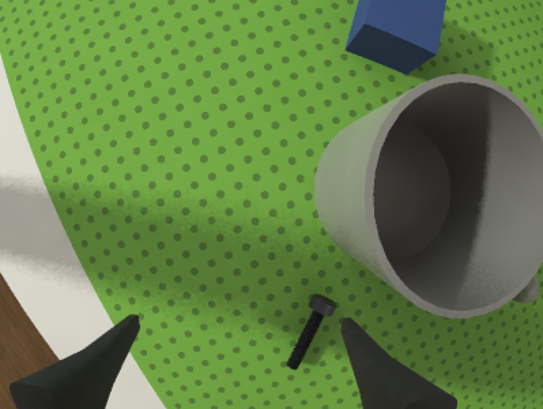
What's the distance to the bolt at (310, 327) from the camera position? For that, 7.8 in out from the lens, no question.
No need to estimate: it's 7.8 in.
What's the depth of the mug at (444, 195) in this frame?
8.1 in from the camera.
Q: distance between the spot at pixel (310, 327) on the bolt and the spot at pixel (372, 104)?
5.3 in
